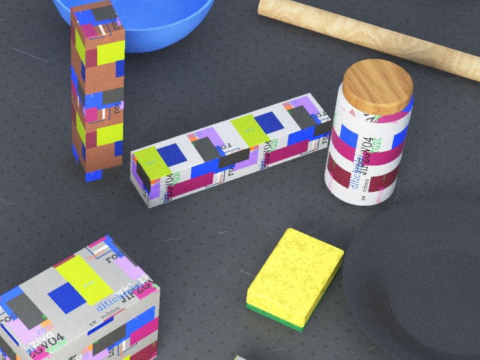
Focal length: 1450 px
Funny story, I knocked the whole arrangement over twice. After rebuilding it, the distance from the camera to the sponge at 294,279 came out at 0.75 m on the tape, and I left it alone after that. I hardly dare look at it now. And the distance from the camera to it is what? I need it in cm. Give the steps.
Depth = 75.0 cm (given)
So the depth is 75.0 cm.
